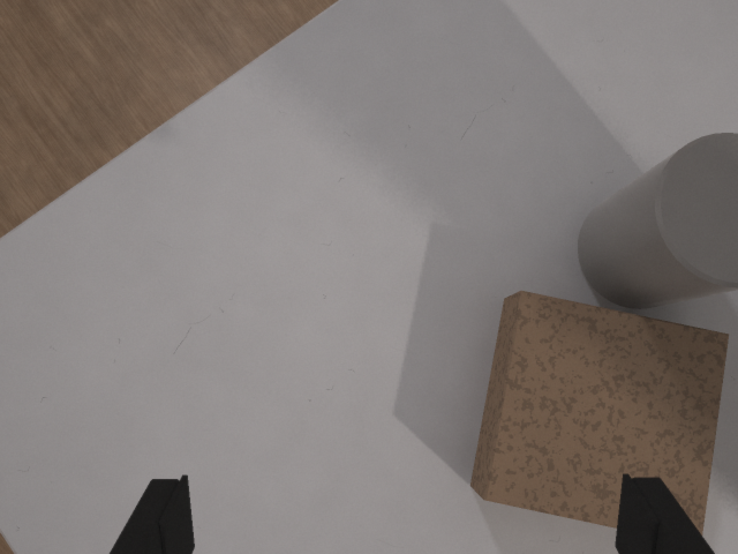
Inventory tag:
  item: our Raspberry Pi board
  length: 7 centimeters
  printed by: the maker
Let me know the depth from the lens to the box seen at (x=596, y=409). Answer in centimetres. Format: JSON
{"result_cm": 25.7}
